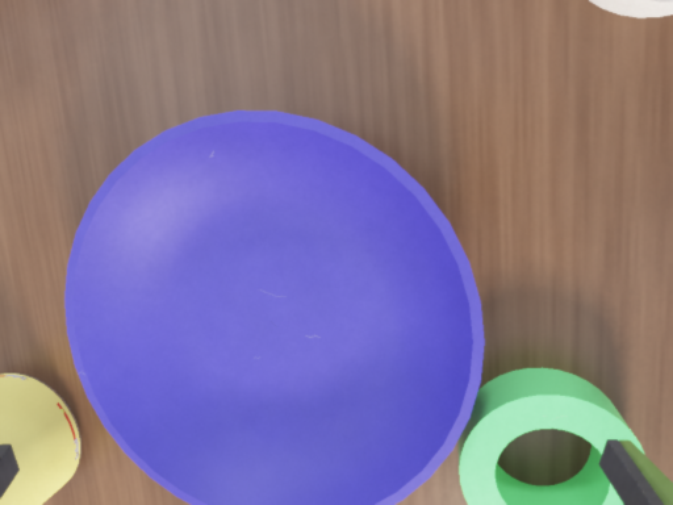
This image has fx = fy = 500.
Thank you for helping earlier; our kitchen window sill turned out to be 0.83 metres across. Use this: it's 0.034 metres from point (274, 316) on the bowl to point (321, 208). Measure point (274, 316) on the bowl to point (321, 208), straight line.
0.034 metres.
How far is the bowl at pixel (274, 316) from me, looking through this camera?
Roughly 0.141 metres.
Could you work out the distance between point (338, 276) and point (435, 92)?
Roughly 0.053 metres.
